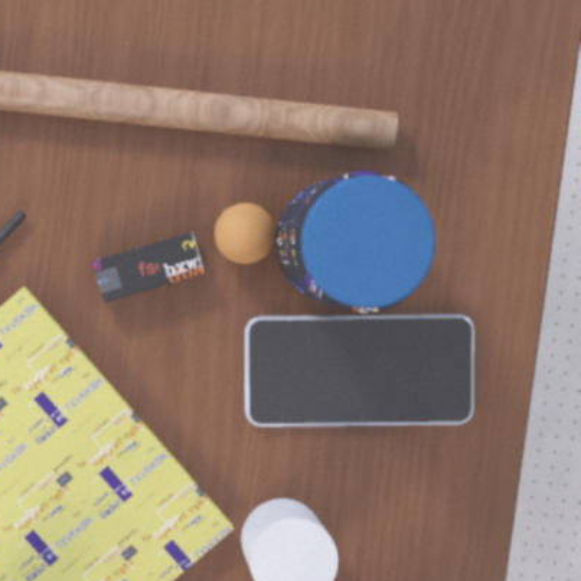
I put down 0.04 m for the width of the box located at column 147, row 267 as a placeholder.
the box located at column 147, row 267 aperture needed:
0.03 m
